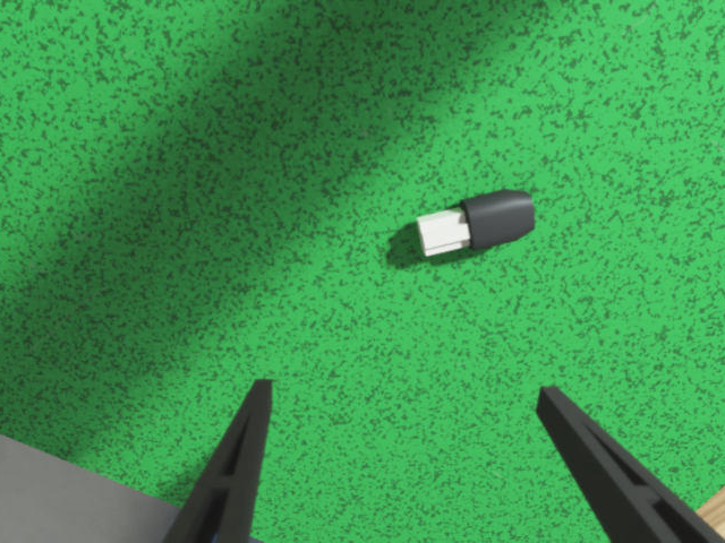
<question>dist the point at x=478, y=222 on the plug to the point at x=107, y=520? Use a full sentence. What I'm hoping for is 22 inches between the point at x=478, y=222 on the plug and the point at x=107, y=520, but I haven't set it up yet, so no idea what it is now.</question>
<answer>The segment joining the point at x=478, y=222 on the plug and the point at x=107, y=520 has a length of 57.3 inches.</answer>
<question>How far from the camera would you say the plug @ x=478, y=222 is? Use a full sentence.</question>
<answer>The distance between the lens and the plug @ x=478, y=222 is 6.2 inches.</answer>
